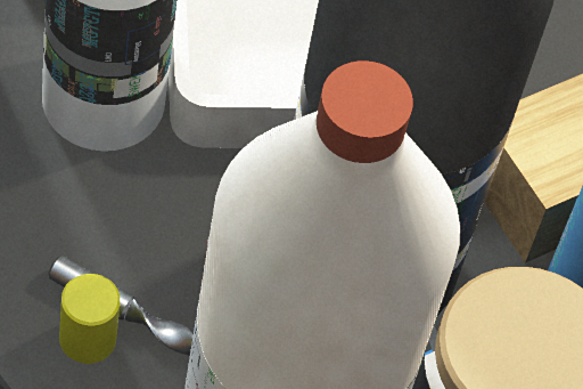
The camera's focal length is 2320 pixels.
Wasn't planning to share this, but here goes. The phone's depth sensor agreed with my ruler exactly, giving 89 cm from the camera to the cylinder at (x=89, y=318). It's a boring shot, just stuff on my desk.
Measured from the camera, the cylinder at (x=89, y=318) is 89 cm away.
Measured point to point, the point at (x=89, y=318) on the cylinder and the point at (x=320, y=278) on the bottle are 21.2 cm apart.
